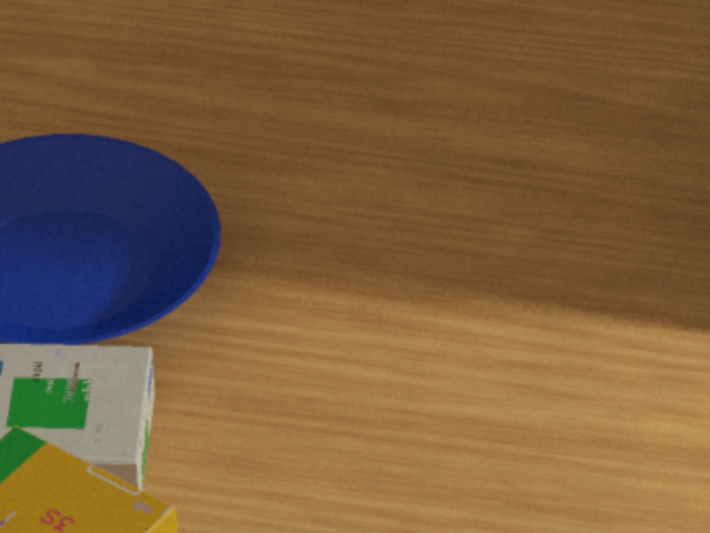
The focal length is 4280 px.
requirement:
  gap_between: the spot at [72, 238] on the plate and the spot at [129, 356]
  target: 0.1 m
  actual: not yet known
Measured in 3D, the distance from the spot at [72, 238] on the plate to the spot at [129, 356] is 0.11 m.
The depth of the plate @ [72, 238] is 1.87 m.
